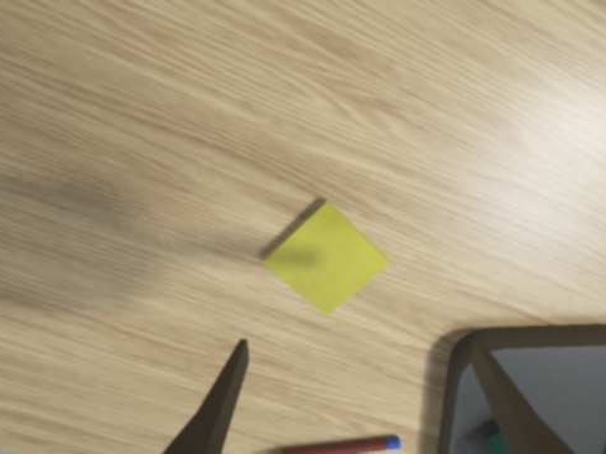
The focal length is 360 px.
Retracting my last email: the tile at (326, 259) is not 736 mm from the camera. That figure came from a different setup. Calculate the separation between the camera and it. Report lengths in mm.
about 207 mm
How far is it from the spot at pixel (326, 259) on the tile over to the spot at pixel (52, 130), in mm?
about 159 mm
